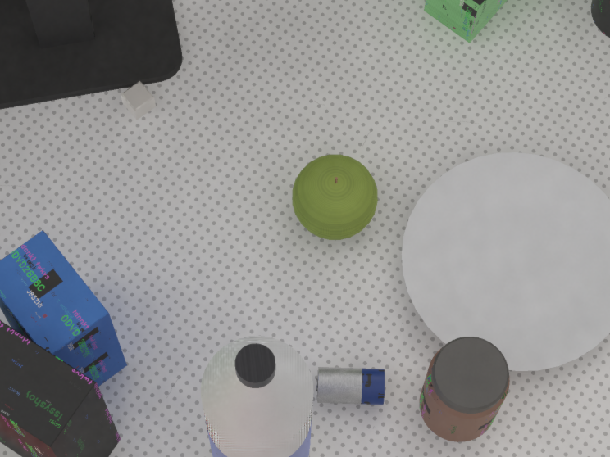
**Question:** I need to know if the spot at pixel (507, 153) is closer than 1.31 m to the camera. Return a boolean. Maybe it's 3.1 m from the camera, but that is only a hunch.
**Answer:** False.

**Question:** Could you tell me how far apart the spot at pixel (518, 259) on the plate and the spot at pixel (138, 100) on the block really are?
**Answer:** 0.4 m.

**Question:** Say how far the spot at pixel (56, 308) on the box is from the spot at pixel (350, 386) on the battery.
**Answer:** 0.29 m.

